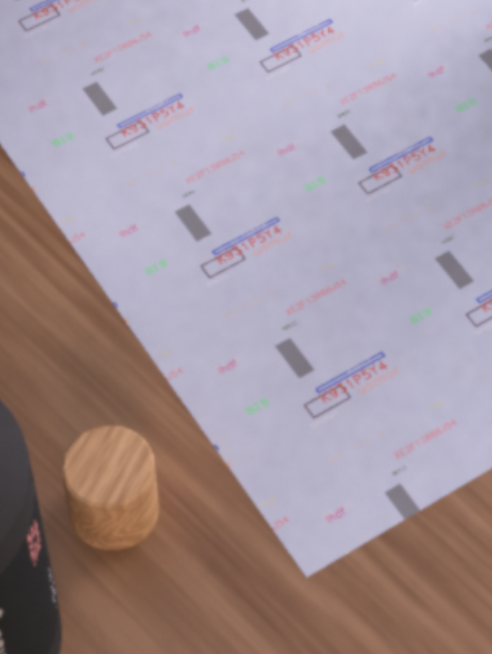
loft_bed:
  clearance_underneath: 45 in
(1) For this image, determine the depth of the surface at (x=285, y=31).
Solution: 31.1 in
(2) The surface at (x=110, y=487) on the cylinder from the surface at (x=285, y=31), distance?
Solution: 8.3 in
